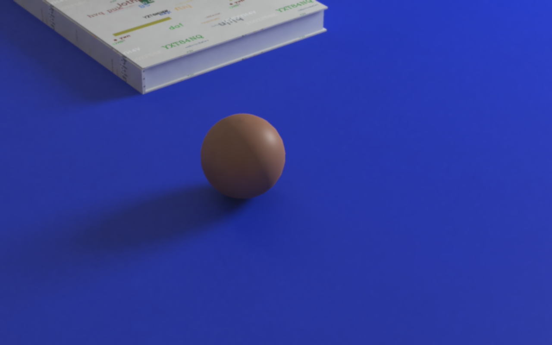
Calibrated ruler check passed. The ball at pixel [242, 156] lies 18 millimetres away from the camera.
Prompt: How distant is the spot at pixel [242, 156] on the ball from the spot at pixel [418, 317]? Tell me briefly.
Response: About 118 millimetres, straight-line.

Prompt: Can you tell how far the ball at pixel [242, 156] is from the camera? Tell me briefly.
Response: 18 millimetres can't be right. It looks like about 574 millimetres.

